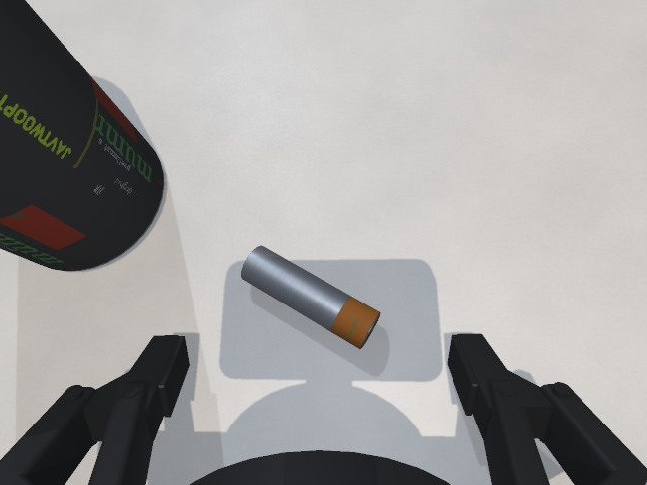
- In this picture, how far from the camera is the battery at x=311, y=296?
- 15.1 cm
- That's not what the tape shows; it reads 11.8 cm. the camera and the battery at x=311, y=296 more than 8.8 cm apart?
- yes
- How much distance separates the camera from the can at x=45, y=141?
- 9.3 cm
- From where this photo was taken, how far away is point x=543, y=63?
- 14.8 cm
